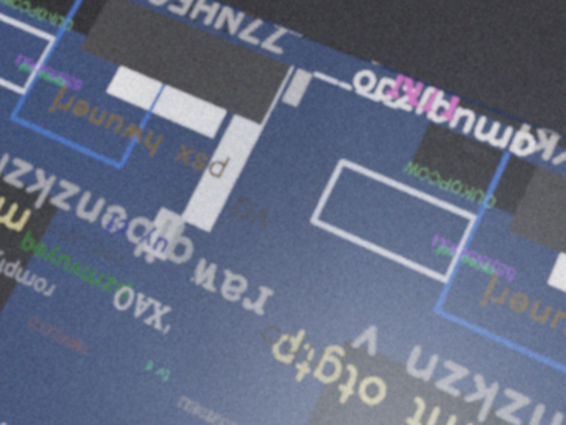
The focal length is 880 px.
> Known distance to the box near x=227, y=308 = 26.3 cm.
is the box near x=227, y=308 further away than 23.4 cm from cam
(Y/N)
Y.
